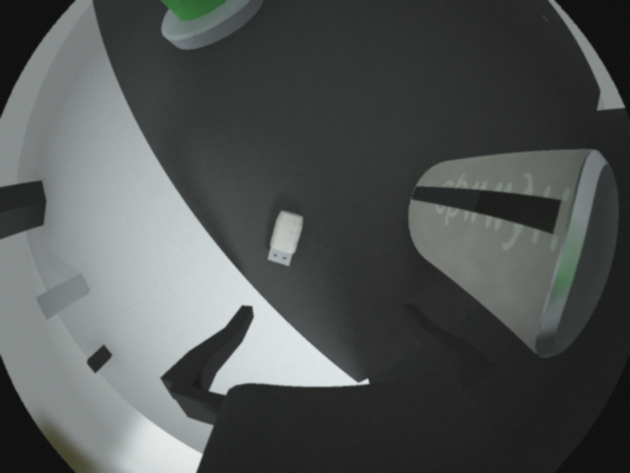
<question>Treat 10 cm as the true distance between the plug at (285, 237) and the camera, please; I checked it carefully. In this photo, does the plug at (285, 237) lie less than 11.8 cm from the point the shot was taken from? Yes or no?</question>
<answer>Yes.</answer>
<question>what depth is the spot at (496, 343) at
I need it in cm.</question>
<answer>Approx. 10.6 cm.</answer>
